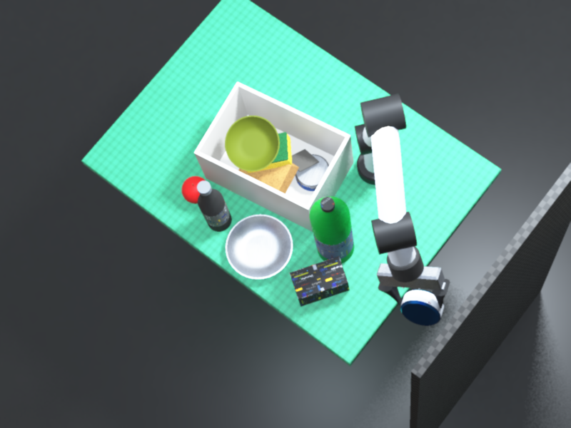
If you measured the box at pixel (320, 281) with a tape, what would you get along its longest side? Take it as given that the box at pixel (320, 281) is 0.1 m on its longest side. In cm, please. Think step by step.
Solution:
Actual span ≈ 10.0 cm (as stated)
No estimate is needed, so the answer is 10.0 cm.
